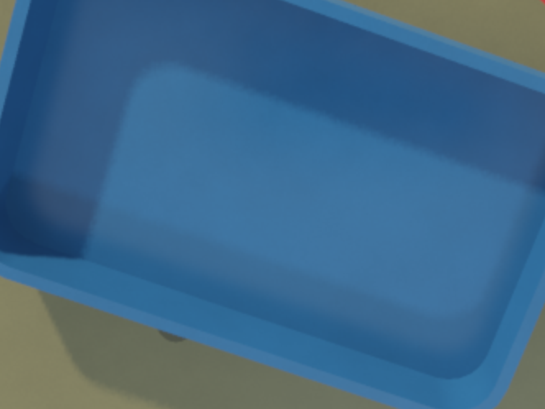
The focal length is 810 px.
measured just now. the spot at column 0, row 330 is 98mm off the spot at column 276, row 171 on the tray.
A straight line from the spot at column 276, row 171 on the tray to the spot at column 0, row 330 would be 98mm long.
